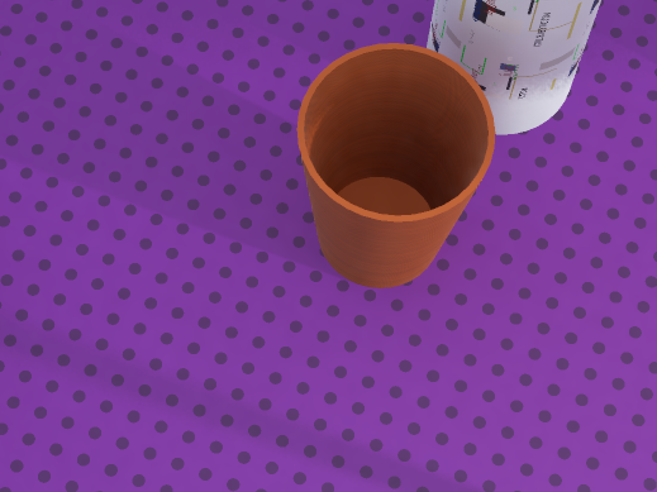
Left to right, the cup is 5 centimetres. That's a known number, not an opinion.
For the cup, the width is 5 centimetres.
